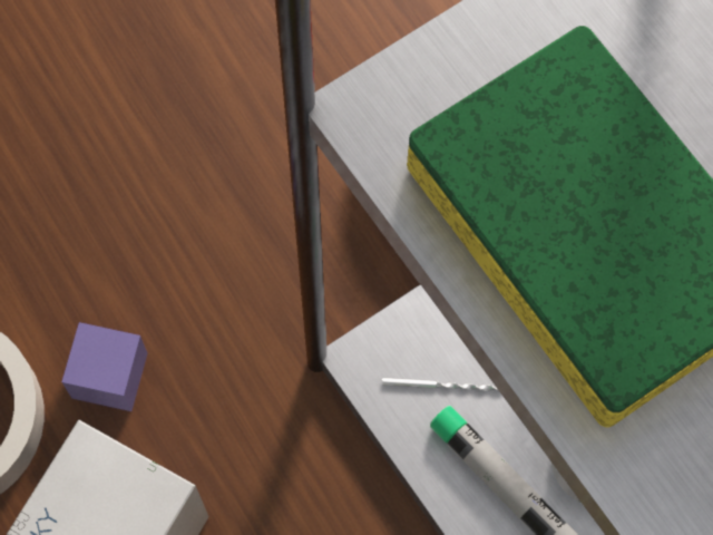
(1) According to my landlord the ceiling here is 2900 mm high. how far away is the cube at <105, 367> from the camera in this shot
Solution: Roughly 832 mm from the viewpoint.
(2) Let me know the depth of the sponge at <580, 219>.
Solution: I'd estimate 522 mm.
